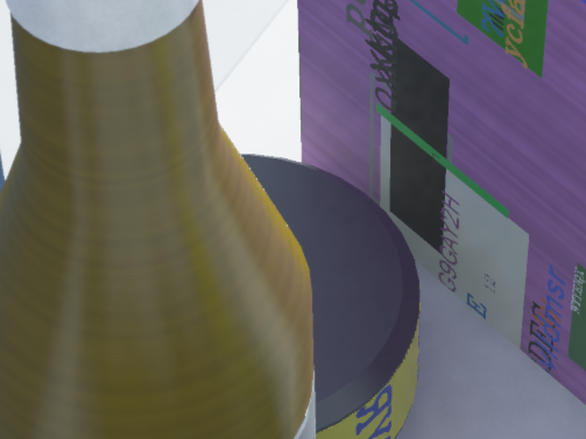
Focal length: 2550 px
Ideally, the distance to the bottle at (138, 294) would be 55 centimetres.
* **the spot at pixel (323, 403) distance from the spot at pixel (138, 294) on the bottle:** 15.1 centimetres
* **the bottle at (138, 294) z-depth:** 40.6 centimetres
